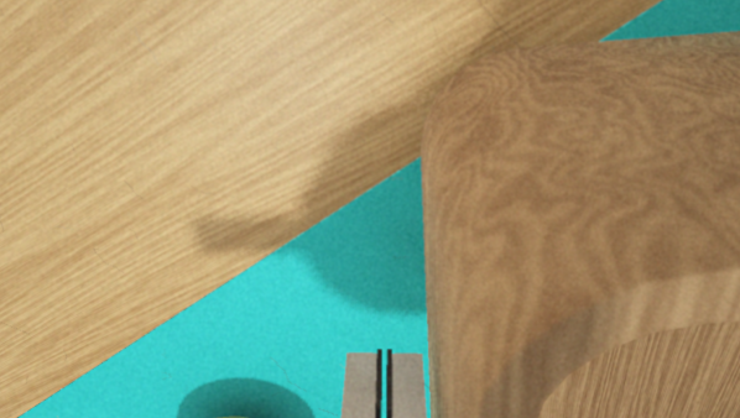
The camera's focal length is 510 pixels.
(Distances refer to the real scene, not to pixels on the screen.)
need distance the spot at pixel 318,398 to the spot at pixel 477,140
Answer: approx. 13.7 cm
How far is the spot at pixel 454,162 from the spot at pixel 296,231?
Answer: approx. 6.9 cm
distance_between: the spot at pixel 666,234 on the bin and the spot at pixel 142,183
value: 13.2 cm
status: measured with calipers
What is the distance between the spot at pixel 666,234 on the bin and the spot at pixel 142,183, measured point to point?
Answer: 13.2 cm
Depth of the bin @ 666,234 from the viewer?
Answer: approx. 5.8 cm
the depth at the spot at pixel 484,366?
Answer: approx. 6.5 cm
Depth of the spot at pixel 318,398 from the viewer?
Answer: approx. 19.6 cm
